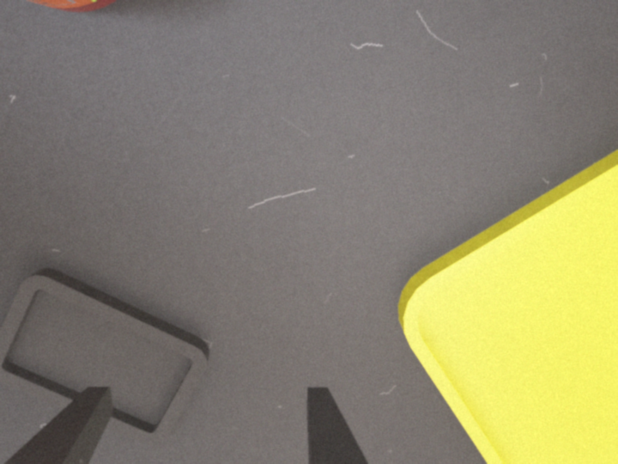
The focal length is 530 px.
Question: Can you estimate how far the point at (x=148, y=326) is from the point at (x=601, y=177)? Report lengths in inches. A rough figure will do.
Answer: 9

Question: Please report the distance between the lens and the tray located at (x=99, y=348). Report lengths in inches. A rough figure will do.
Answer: 11

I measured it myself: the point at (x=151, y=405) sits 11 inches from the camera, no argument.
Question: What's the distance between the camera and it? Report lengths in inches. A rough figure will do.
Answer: 11

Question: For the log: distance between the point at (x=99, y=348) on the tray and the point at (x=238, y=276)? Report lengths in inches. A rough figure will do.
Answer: 3

